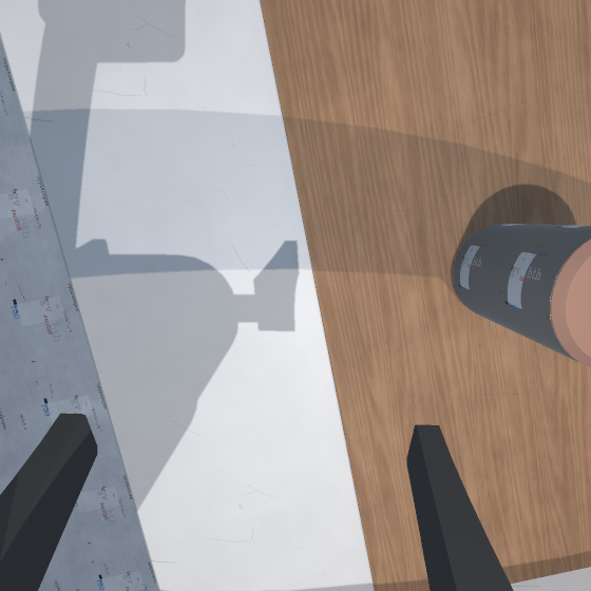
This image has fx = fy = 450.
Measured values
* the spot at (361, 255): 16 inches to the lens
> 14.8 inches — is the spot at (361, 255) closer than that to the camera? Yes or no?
no
